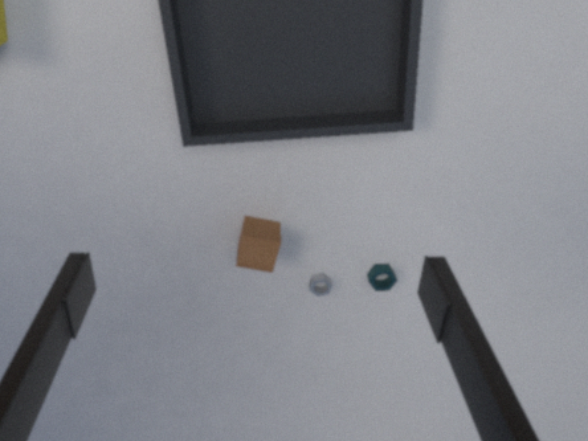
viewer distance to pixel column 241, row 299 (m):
0.428
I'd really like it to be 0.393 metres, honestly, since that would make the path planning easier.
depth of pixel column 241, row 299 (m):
0.428
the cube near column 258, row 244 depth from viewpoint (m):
0.366
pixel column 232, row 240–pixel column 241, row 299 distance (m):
0.059
